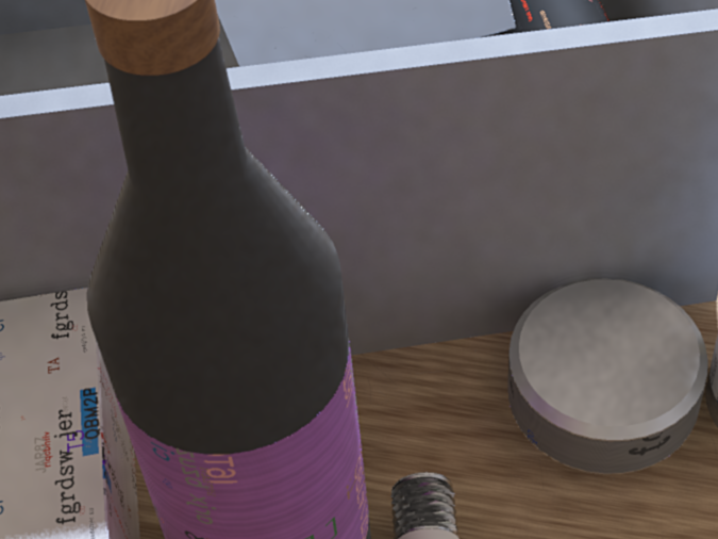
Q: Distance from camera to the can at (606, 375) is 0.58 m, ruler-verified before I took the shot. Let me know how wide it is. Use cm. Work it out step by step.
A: Depth ≈ 58.0 cm (as stated)
Edges: (509, 372), (705, 379)
Apparent span = √((705 - 509)² + (379 - 372)²) = 196 px
Focal length ≈ 1380 px
True span = depth · apparent span / focal length = 58.0 · 196 / 1380 = 8.2 cm
